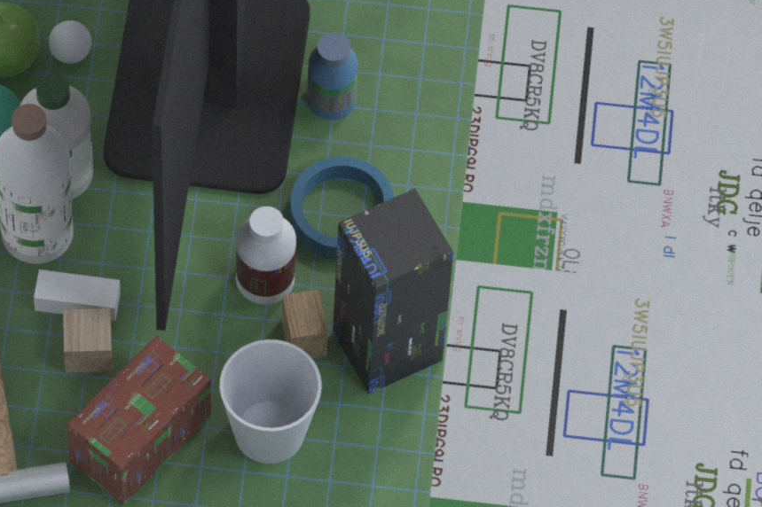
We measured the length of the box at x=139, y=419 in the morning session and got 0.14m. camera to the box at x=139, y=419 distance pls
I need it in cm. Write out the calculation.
Real size = 14.0 cm (as stated)
Edges: (85, 473), (194, 365)
Size in the image = √((194 − 85)² + (473 − 365)²) = 153 px
Focal length ≈ 4490 px
Depth = focal length × real size / size in the image = 4490 × 14.0 / 153 = 410.8 cm
